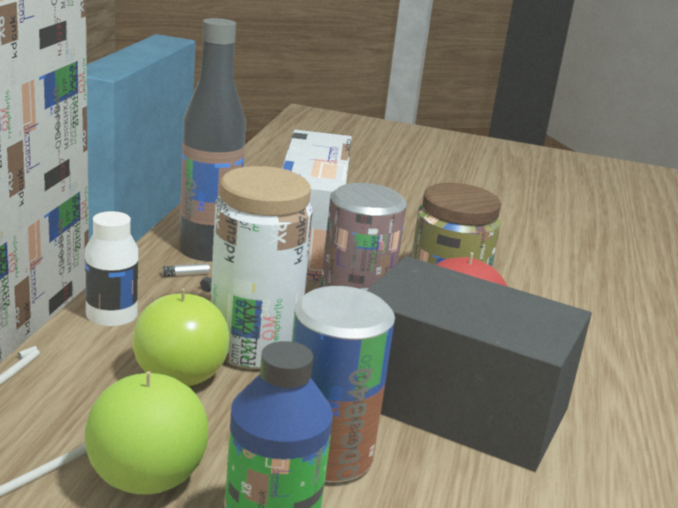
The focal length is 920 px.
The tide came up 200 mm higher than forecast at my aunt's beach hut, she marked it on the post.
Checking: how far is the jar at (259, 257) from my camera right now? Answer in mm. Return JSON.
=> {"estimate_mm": 695}
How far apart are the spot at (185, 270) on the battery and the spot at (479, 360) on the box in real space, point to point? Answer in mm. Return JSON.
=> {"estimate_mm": 338}
